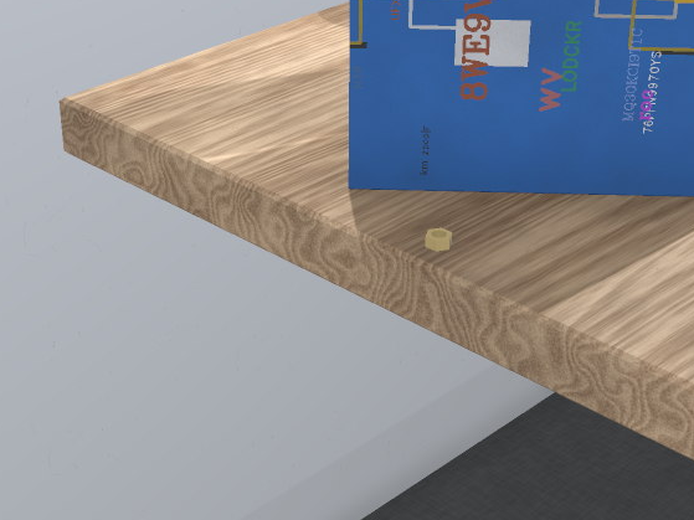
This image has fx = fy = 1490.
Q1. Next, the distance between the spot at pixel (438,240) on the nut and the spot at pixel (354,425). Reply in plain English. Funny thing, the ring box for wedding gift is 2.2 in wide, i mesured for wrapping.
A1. Roughly 34.8 in.

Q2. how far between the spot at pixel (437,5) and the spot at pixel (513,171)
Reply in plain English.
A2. Around 3.1 in.

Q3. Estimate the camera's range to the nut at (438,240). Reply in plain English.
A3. Around 22.9 in.

